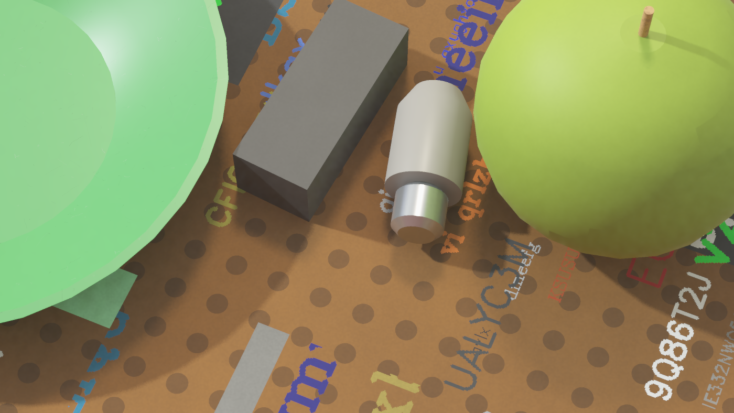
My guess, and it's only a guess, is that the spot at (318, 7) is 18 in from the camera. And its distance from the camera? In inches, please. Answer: 20.6
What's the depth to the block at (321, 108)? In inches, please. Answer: 19.1
